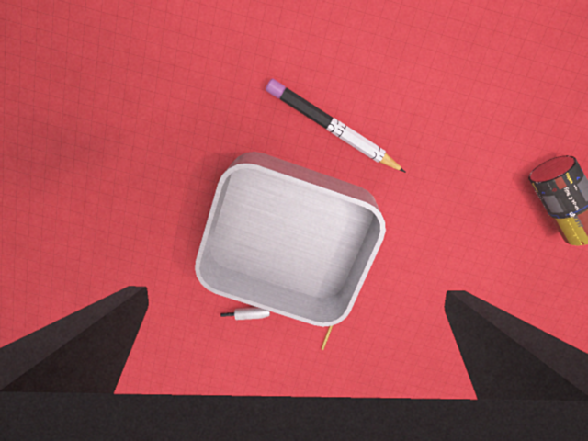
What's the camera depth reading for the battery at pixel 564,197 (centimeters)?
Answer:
30.9
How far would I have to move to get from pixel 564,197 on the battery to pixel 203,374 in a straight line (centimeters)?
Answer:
34.3
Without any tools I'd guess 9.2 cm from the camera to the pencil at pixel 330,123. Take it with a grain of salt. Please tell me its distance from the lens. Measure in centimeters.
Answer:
32
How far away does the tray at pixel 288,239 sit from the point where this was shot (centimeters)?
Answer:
36.1
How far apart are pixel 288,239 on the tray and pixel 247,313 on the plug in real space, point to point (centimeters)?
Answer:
7.8
